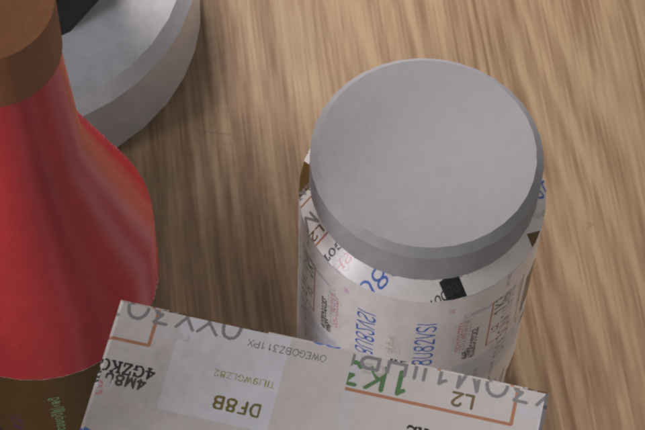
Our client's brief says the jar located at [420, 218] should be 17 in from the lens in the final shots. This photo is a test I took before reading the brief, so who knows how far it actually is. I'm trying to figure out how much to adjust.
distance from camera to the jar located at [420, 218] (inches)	19.9
